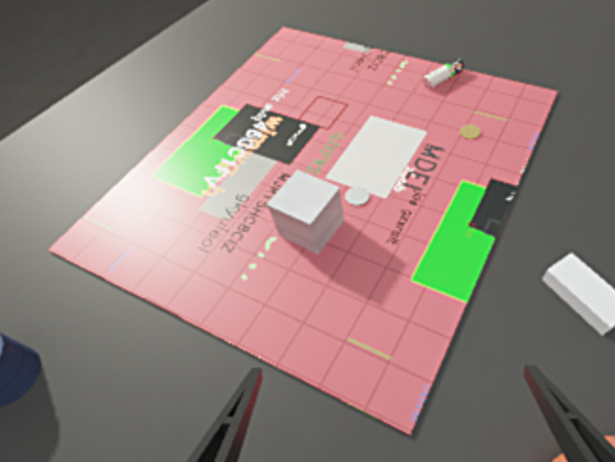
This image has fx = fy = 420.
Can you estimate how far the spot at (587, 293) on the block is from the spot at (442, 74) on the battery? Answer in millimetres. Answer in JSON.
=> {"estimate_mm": 286}
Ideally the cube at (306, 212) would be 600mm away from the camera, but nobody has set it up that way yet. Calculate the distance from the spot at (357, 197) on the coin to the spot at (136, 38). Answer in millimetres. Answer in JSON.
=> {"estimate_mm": 1928}
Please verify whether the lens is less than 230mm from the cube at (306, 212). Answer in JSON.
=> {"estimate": false}
